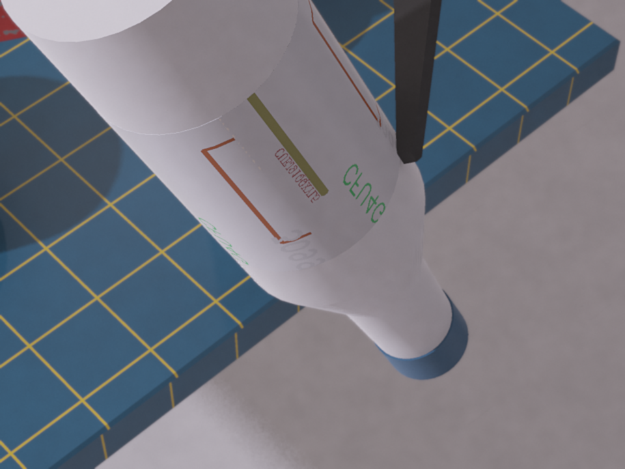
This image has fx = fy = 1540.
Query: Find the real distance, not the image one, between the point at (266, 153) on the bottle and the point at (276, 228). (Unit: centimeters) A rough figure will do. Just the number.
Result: 3
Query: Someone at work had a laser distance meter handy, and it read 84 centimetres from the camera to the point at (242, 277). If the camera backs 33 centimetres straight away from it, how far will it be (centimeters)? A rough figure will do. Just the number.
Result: 117
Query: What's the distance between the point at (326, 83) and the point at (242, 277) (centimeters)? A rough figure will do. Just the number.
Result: 46
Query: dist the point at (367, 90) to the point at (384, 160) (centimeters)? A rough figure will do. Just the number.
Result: 2
